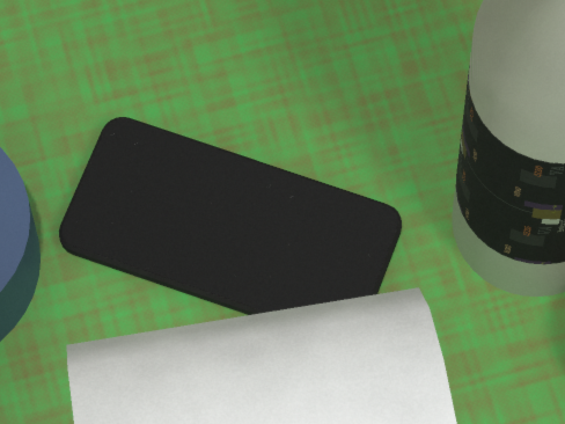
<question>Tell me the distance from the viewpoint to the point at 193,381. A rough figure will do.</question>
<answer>82cm.</answer>
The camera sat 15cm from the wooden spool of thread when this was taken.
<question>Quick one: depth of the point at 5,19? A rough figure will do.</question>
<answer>127cm.</answer>
